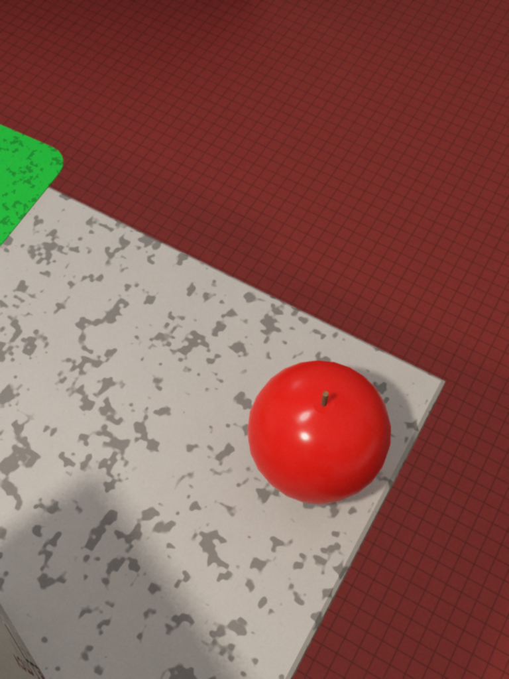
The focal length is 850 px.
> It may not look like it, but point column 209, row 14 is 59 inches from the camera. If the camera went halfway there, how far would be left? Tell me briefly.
It works out to 29.5 inches.
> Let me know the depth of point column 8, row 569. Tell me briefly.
11.9 inches.
